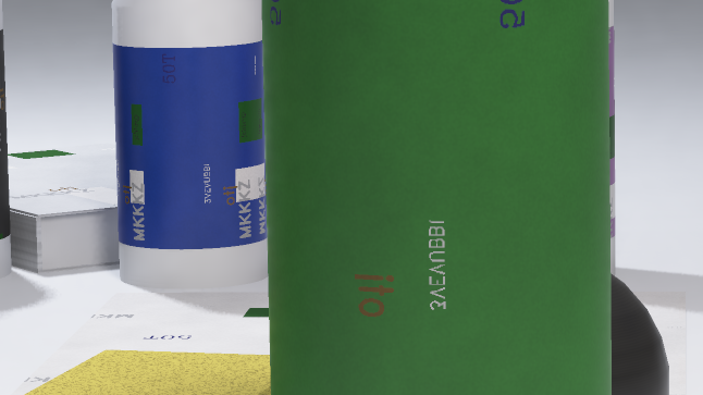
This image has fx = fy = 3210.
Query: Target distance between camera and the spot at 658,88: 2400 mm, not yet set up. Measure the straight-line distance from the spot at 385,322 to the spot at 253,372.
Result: Close to 153 mm.
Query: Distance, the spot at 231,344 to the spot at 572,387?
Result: I get 401 mm.
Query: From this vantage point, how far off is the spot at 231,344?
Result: 1082 mm from the camera.
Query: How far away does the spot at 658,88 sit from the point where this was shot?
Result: About 1863 mm.
